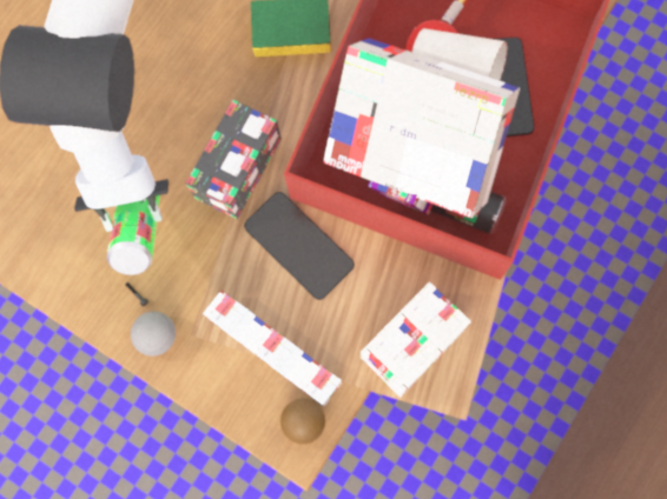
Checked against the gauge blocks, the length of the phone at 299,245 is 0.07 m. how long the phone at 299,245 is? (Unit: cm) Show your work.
True size = 7.0 cm (your figure)
There's nothing to calculate: the length is 7.0 cm.
